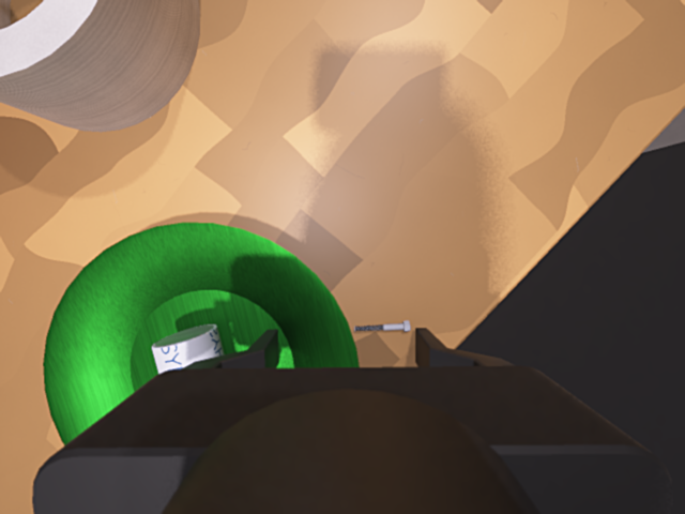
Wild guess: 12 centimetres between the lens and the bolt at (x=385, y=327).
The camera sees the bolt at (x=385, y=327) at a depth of 14 centimetres.
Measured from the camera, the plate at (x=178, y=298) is 14 centimetres away.
